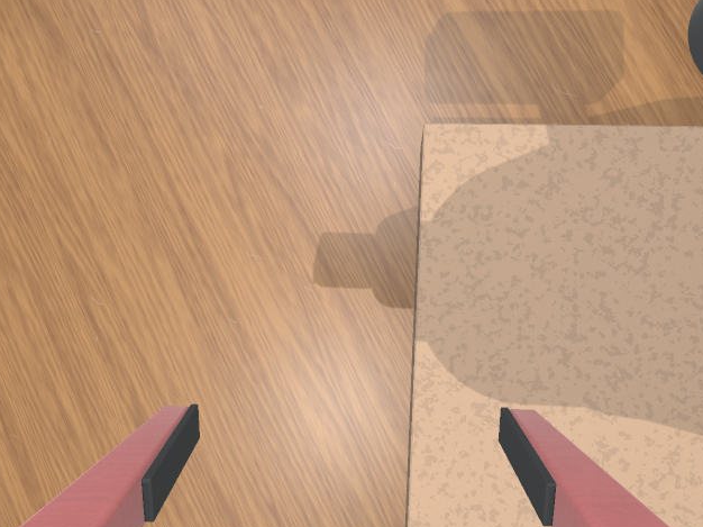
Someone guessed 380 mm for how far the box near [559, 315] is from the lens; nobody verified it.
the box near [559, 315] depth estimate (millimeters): 217
